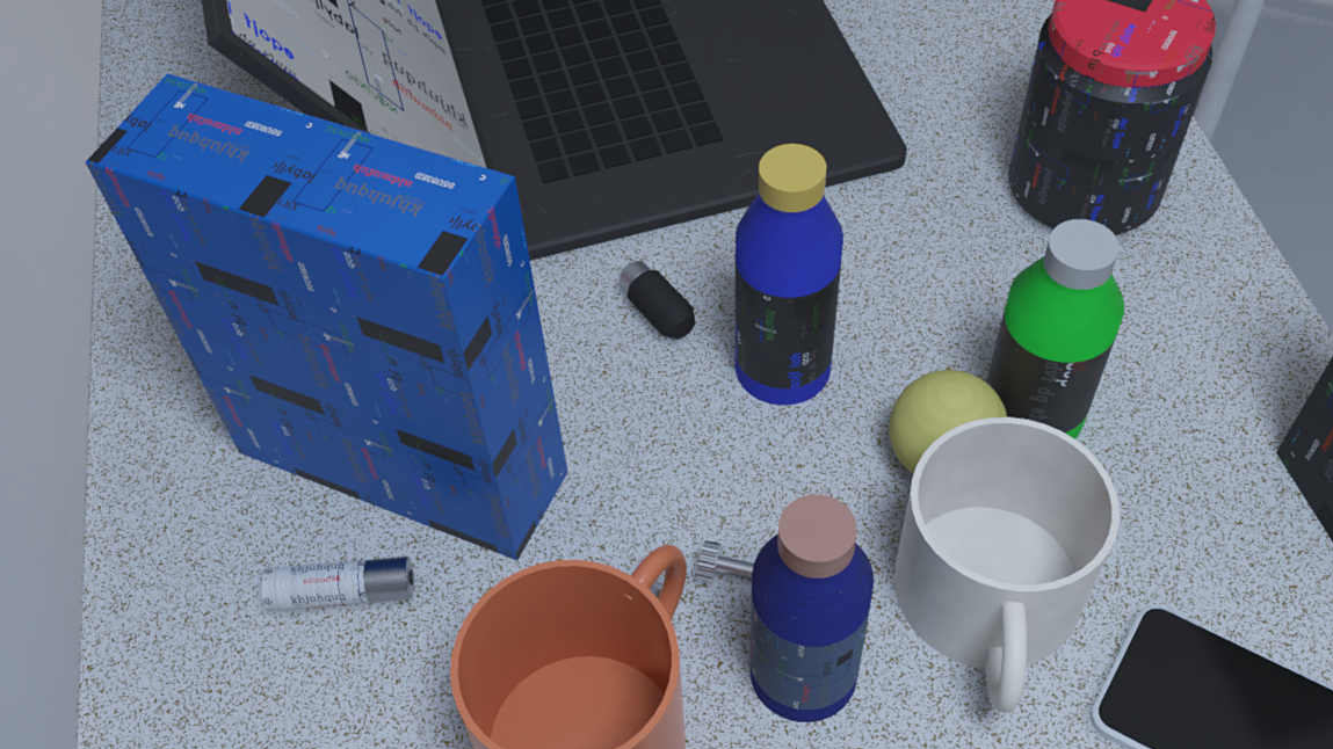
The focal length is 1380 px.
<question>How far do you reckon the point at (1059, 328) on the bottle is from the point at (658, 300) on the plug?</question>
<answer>8.5 inches</answer>
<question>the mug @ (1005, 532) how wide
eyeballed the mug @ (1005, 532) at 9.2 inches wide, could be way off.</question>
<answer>3.3 inches</answer>
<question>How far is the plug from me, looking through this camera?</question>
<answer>29.2 inches</answer>
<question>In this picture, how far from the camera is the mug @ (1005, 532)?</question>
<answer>26.3 inches</answer>
